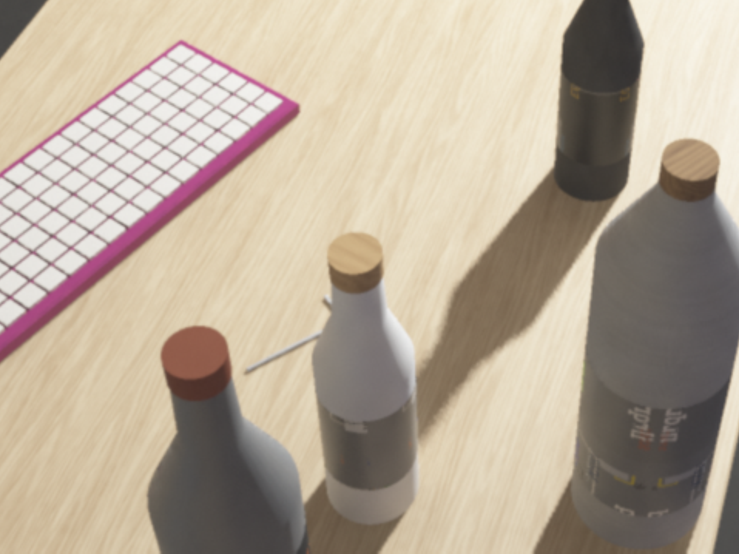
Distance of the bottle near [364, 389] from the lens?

84.7 cm

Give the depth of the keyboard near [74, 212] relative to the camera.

109.8 cm

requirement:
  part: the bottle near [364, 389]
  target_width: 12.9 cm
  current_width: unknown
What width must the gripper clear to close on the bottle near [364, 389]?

5.7 cm

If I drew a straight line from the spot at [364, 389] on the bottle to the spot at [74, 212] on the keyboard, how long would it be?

36.5 cm

